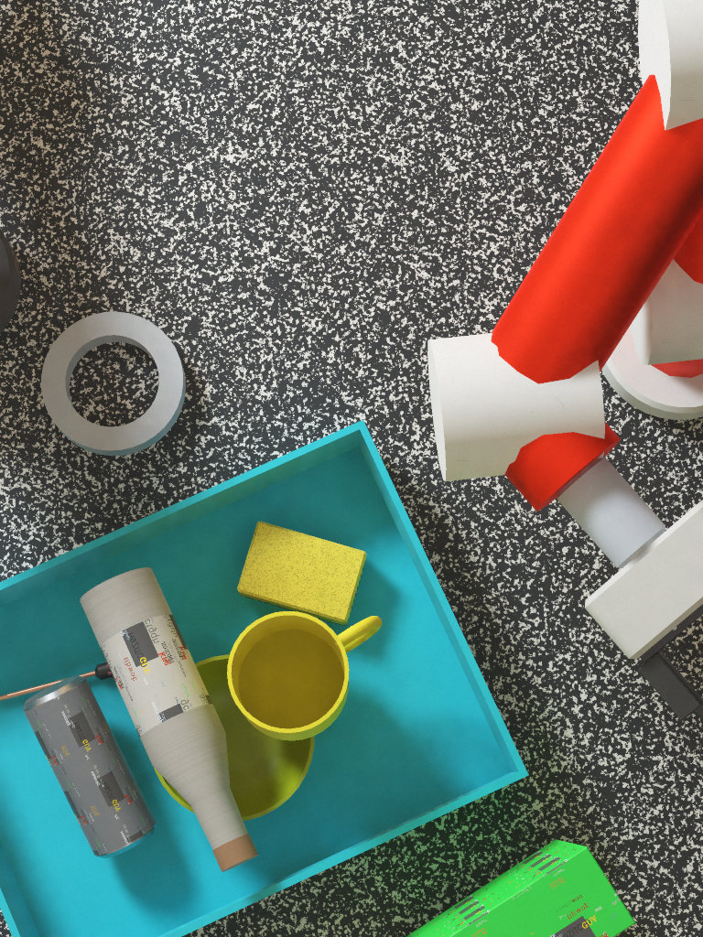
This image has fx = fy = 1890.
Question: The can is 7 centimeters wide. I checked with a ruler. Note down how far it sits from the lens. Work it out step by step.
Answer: True span = 7.0 cm, as given
Edge pixels: (58, 783), (121, 752)
Span in pixels = √((121 - 58)² + (783 - 752)²) = 70 px
Depth = focal length × true span / span in pixels = 1890 × 7.0 / 70 = 189.0 cm
